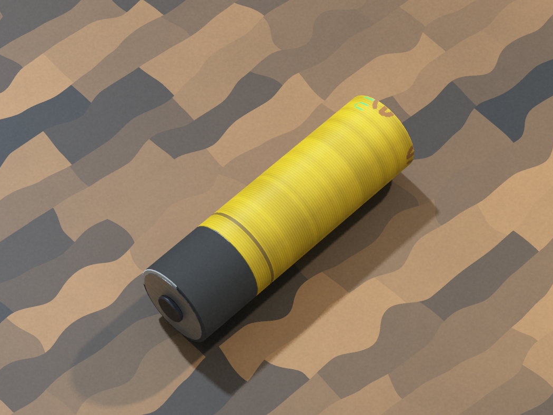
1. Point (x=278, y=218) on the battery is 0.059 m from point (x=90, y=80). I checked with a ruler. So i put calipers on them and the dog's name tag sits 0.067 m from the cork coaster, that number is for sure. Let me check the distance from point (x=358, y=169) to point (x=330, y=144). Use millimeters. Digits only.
7
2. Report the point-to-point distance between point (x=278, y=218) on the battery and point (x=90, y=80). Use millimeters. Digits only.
59
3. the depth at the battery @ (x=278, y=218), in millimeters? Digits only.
358
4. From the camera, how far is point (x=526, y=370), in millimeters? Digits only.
357
